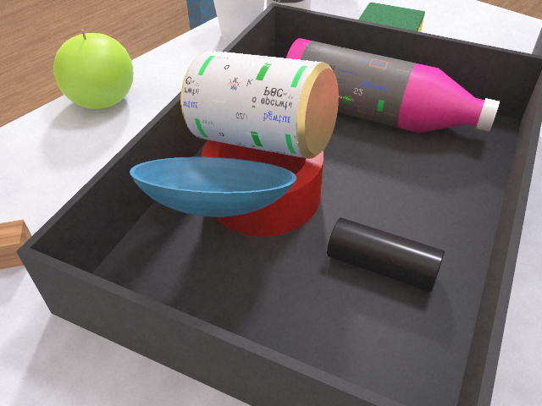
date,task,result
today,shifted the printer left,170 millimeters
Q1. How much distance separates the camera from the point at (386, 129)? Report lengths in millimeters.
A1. 549 mm

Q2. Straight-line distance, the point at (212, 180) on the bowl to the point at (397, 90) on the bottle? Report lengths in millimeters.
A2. 208 mm

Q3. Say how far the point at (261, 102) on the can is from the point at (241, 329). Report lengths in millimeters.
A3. 167 mm

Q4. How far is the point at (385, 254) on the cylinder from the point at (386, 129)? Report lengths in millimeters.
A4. 194 mm

